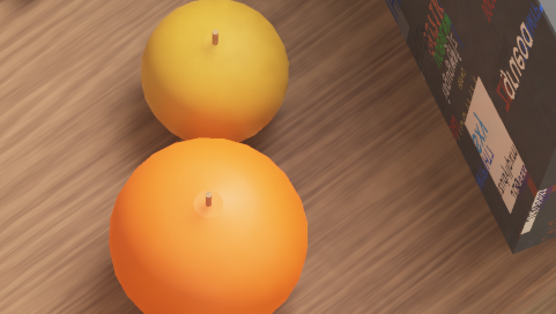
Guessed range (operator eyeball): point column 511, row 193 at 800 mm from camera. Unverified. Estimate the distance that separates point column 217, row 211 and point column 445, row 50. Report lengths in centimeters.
13.1
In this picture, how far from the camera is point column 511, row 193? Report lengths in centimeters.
88.4
